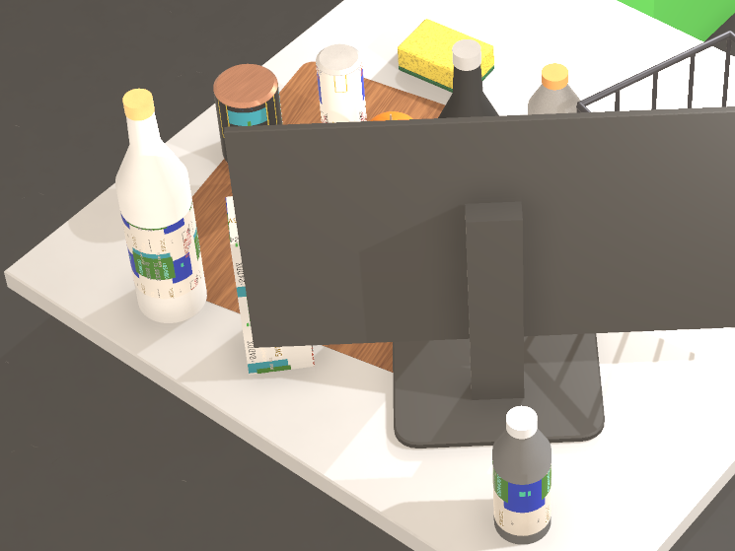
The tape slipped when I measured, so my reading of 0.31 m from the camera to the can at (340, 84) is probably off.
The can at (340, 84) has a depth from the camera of 2.49 m.
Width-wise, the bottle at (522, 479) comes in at 0.06 m.
